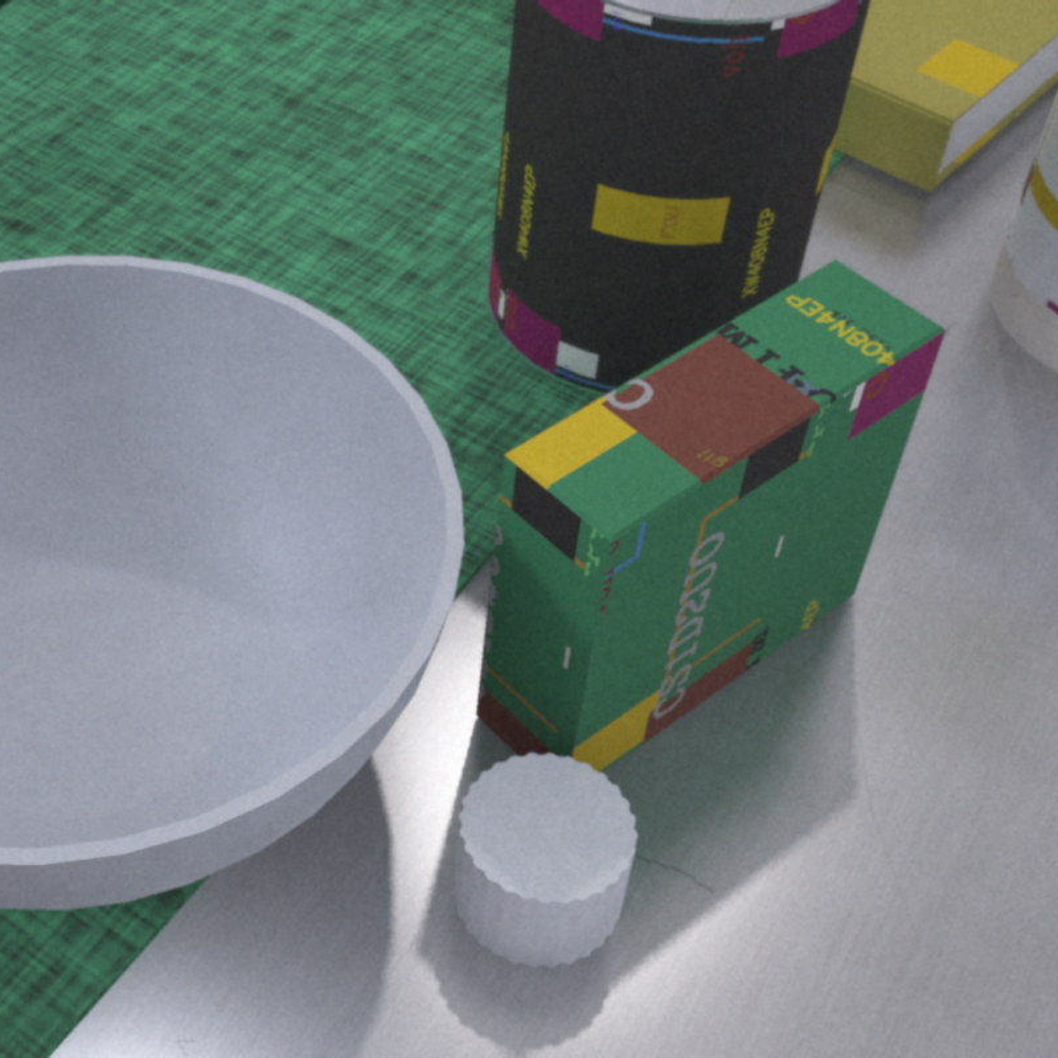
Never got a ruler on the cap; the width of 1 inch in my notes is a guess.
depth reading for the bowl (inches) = 15.1
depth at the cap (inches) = 12.4
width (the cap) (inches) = 1.2
